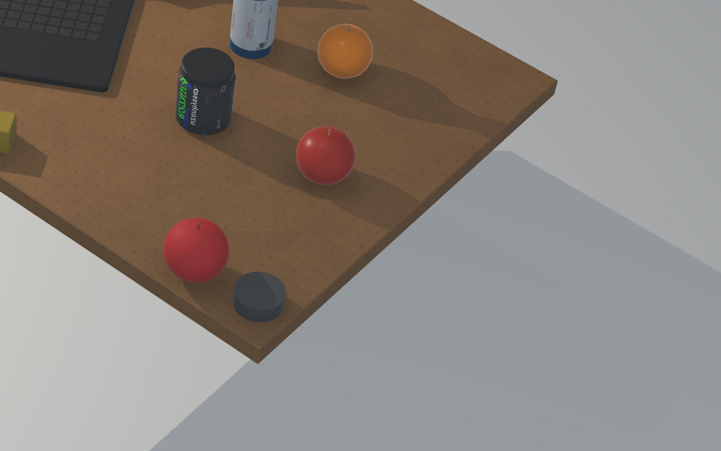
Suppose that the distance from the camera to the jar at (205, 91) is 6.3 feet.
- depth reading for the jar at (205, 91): 6.3 feet
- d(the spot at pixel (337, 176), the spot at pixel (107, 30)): 1.2 feet
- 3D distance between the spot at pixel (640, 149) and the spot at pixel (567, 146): 0.4 feet
